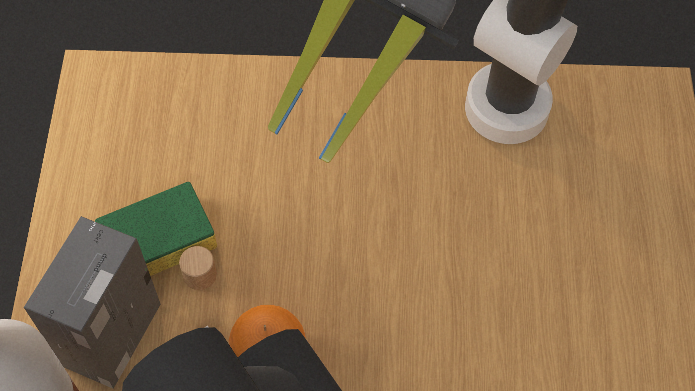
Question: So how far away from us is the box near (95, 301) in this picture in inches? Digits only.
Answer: 37

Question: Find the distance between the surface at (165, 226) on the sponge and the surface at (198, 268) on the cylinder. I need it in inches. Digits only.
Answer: 2.4

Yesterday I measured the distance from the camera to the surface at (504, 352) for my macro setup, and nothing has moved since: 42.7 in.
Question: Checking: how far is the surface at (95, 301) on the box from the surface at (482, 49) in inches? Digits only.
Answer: 19

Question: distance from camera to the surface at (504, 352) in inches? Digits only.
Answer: 42.7

